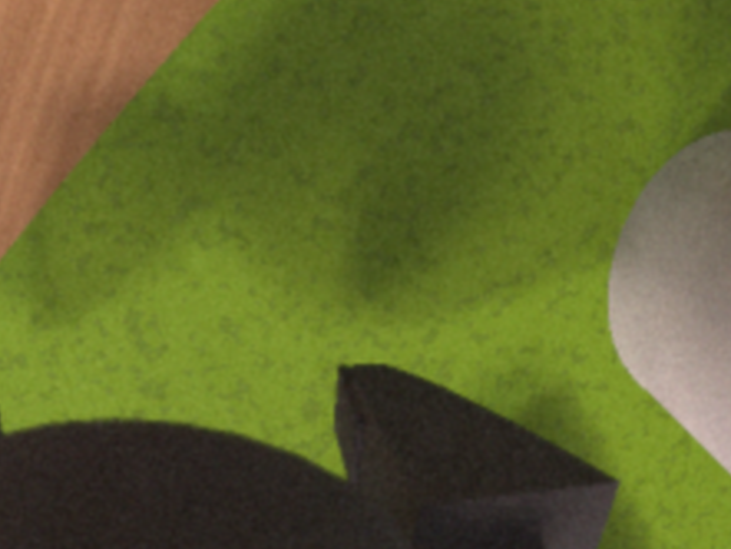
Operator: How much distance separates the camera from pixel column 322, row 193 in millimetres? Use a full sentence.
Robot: The depth at pixel column 322, row 193 is 157 mm.
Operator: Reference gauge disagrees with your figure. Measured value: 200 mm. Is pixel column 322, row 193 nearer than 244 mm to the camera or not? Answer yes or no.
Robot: Yes.
